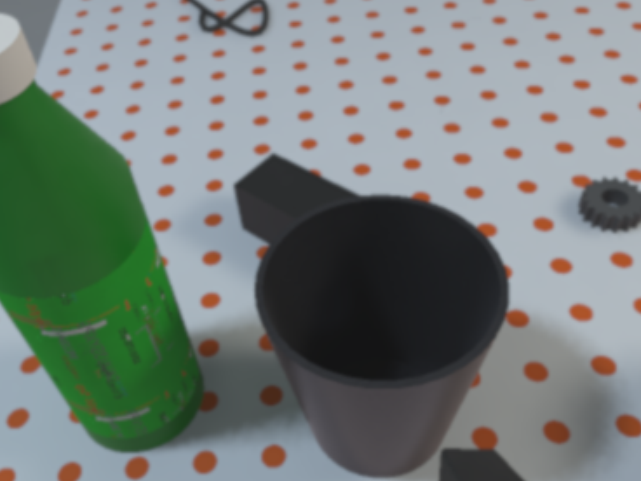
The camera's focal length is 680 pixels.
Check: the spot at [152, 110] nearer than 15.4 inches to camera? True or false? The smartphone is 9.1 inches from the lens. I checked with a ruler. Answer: False
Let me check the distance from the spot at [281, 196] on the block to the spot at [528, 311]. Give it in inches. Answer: Approximately 5.5 inches.
